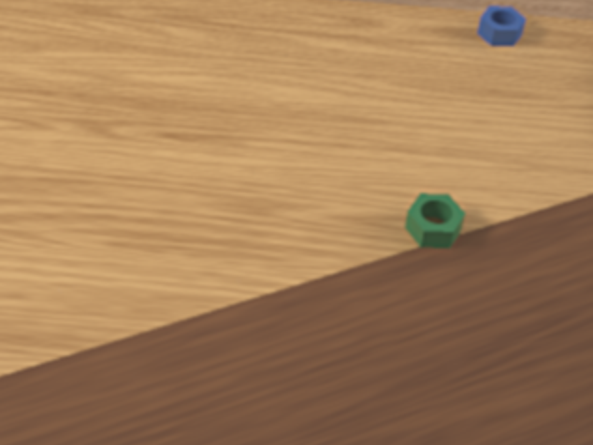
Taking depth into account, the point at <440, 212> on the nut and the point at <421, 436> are 9.4 cm apart.
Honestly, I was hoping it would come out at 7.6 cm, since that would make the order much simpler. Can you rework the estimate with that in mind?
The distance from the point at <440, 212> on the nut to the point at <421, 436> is 9.4 cm.
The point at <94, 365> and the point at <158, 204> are 7.4 cm apart.
